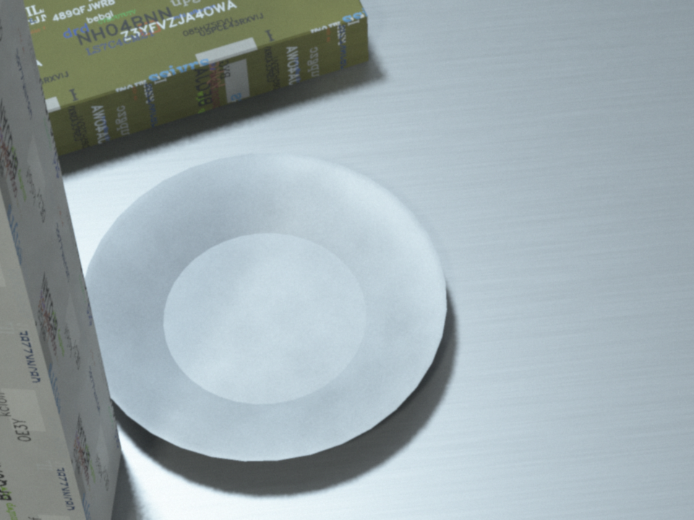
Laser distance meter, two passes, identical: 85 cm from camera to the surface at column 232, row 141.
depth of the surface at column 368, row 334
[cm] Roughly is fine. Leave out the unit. 79
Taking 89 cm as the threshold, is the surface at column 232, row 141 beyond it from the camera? no
